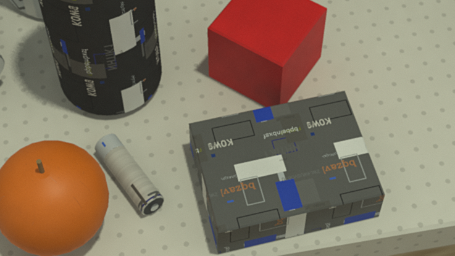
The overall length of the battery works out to 0.053 meters.
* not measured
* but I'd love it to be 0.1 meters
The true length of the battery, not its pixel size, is 0.053 meters.
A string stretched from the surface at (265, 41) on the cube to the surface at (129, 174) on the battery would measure 0.105 meters.
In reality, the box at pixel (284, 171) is 0.092 meters wide.
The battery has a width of 0.014 meters.
